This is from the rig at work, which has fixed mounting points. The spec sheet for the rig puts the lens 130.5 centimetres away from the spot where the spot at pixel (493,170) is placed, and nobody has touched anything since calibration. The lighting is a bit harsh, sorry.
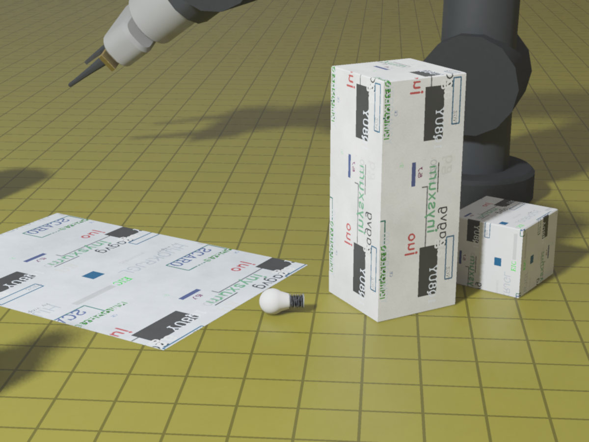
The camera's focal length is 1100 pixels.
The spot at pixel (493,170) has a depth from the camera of 130.5 centimetres.
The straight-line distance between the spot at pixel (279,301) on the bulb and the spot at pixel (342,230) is 8.9 centimetres.
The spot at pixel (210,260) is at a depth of 113.7 centimetres.
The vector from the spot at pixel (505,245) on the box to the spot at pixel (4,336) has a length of 46.3 centimetres.
